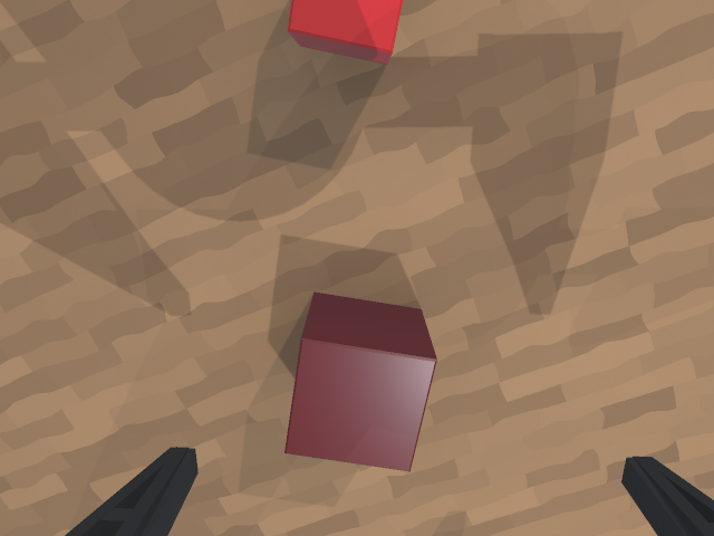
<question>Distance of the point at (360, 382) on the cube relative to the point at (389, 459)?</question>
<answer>approx. 26 mm</answer>
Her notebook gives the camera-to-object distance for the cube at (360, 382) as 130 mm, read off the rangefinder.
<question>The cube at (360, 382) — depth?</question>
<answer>130 mm</answer>
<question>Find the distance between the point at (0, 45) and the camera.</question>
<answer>approx. 140 mm</answer>
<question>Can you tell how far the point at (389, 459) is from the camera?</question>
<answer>approx. 137 mm</answer>
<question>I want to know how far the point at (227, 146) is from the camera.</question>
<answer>approx. 148 mm</answer>
